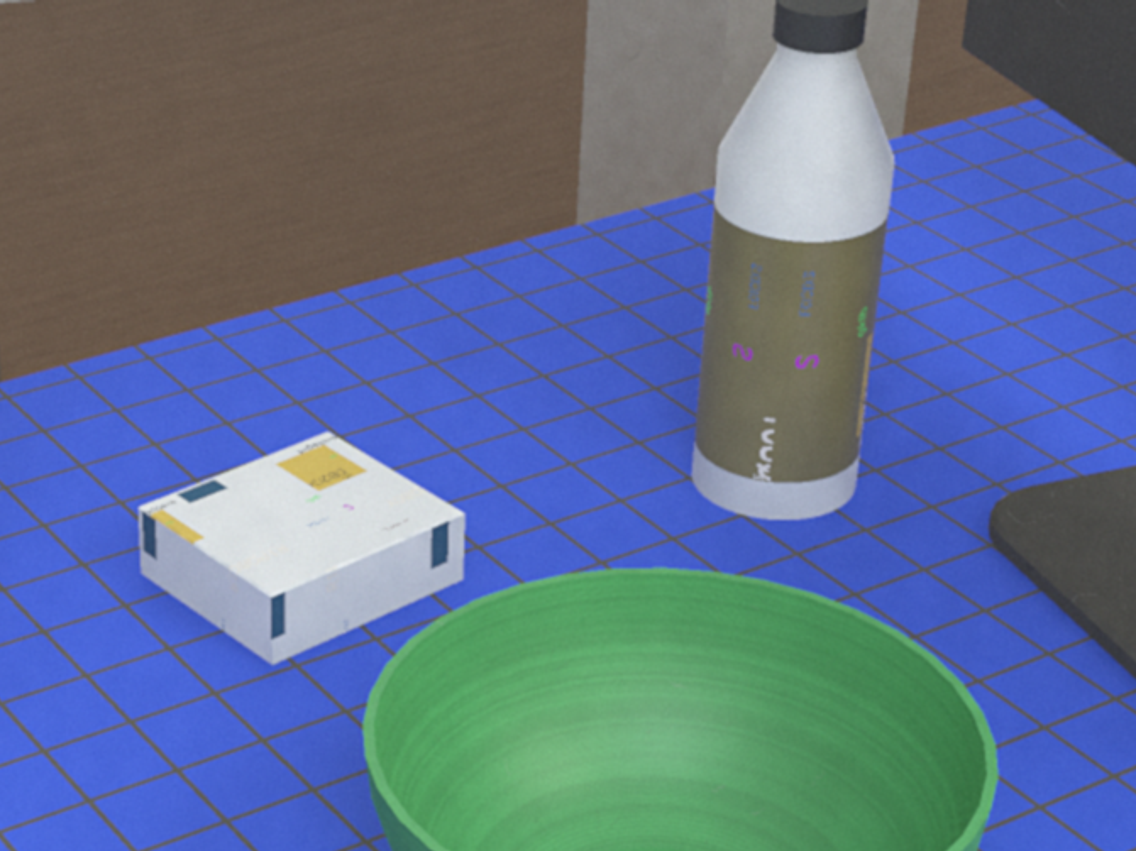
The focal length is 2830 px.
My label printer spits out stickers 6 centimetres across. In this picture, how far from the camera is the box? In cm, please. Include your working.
Real size ≈ 9.4 cm
Endpoints: (176, 597), (433, 495)
Apparent size = √((433 - 176)² + (597 - 495)²) = 277 px
Distance from the camera = focal length × real size / apparent size = 2830 × 9.4 / 277 = 96.0 cm
